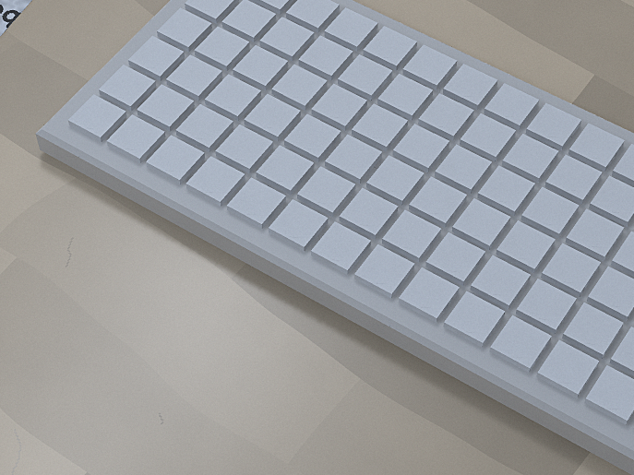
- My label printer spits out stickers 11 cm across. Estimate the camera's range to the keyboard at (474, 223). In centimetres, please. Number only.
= 54.1
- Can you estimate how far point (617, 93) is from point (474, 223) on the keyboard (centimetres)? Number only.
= 10.4
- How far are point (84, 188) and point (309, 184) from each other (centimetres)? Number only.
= 9.1
